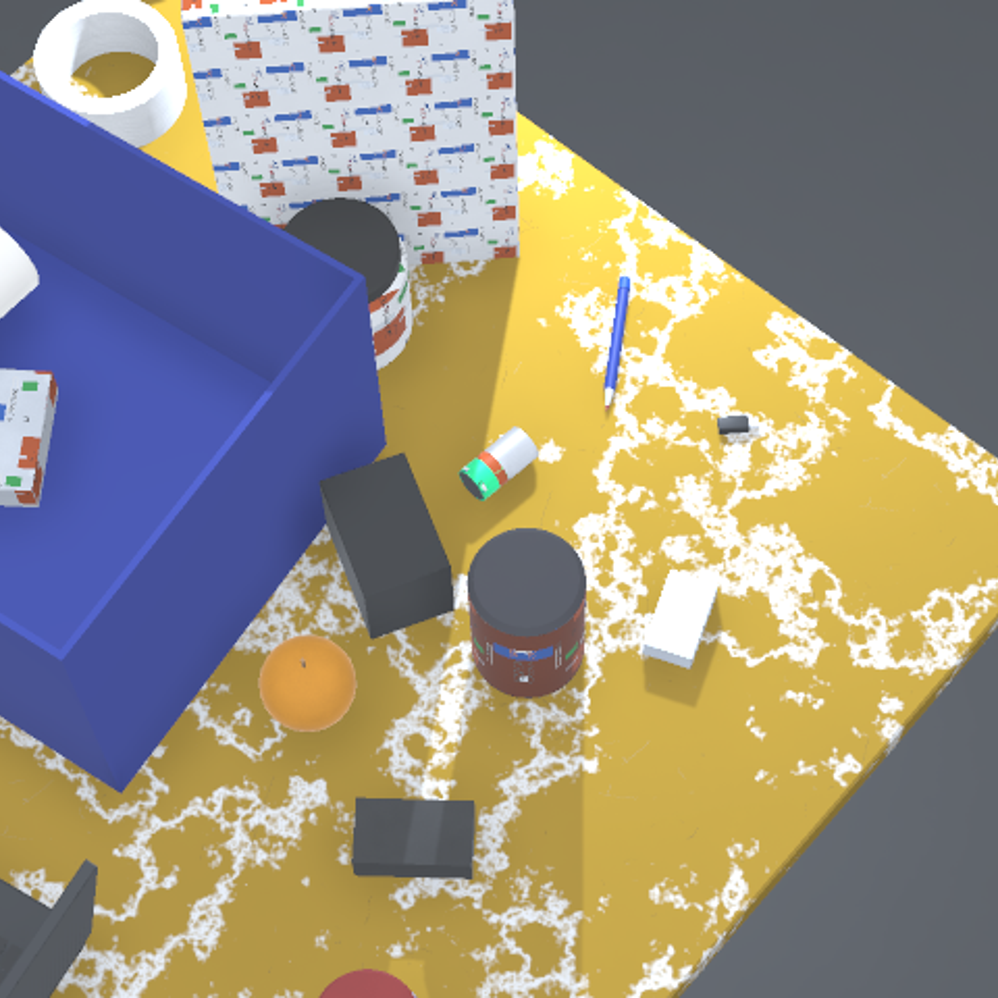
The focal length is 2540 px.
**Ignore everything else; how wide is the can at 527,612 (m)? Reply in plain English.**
It's about 0.07 m across.

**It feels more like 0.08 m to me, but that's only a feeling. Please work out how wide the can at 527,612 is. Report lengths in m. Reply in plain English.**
I'd put it at 0.07 m.

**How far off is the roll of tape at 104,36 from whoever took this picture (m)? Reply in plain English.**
Around 1.87 m.

